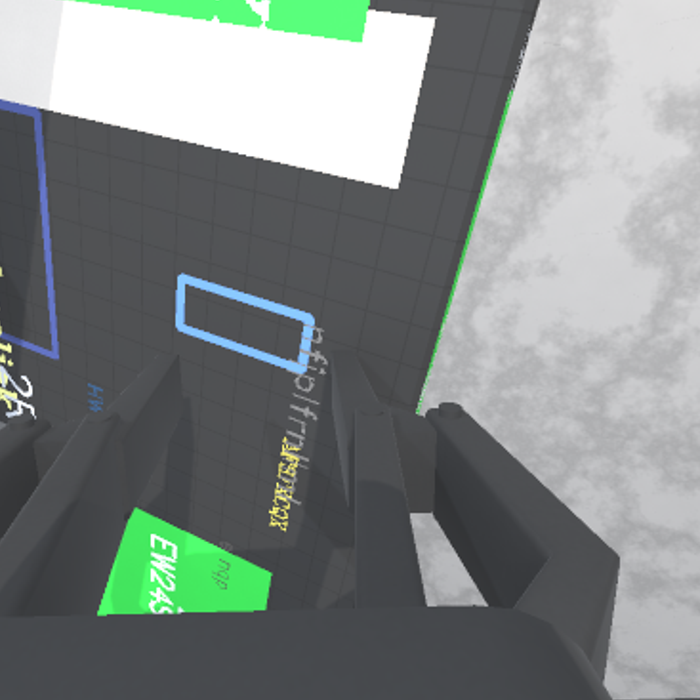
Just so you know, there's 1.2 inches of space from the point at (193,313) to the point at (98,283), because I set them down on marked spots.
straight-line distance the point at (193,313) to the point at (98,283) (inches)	1.2
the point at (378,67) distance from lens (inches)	3.7
